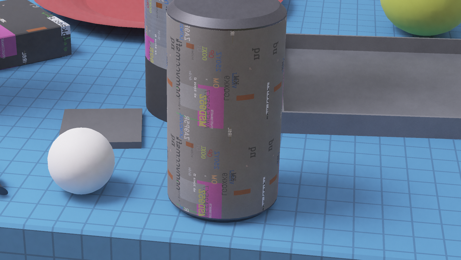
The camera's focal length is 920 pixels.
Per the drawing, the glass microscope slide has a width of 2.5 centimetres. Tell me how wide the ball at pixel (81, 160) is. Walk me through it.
Distance from the camera ≈ 54.1 cm
Edges: (47, 161), (114, 161)
Apparent size = 114 − 47 = 67 px
Real size = distance from the camera × apparent size / focal length = 54.1 × 67 / 920 = 3.9 cm
